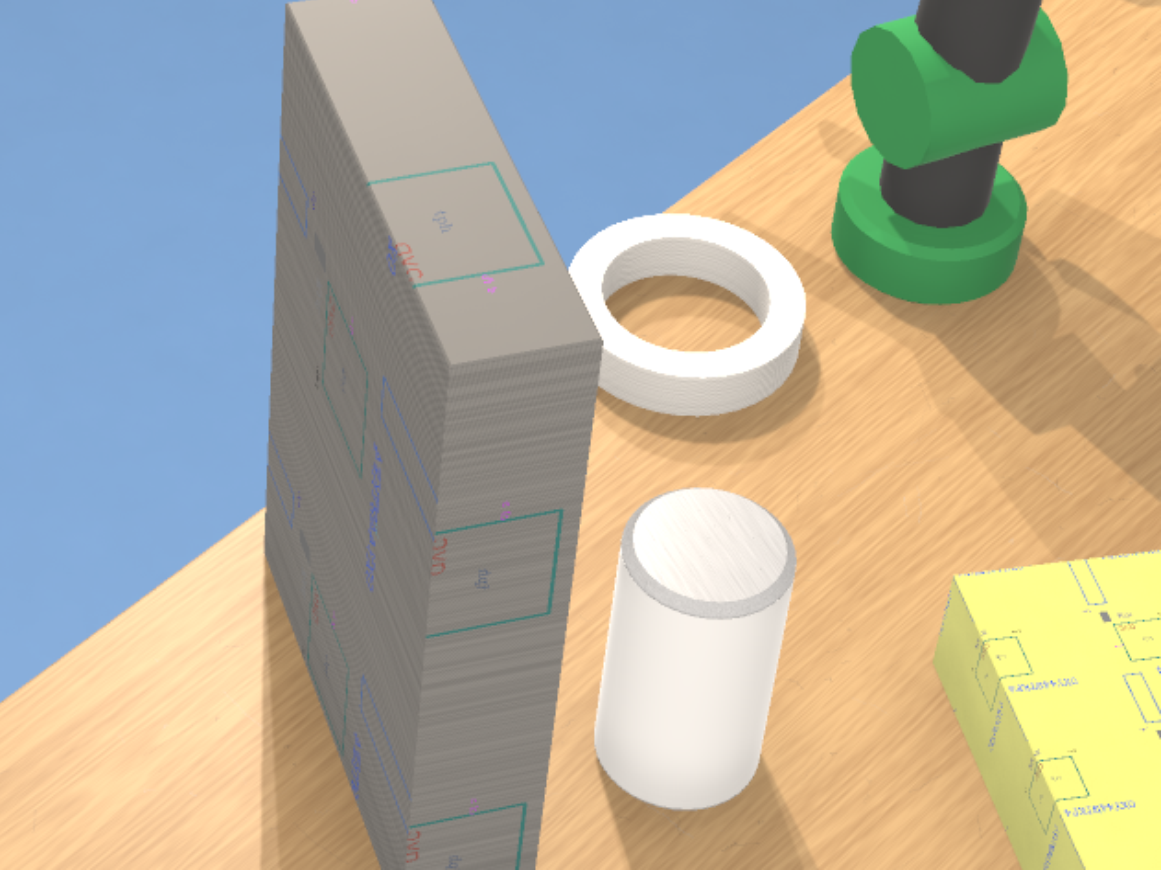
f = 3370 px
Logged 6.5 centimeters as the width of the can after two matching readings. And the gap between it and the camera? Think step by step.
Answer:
True size ~ 6.5 cm, as given
Edges: (607, 634), (778, 663)
Size in the image = sqrt((778 - 607)**2 + (663 - 634)**2) = 173 px
Distance = focal length * true size / size in the image = 3370 * 6.5 / 173 = 126.6 cm
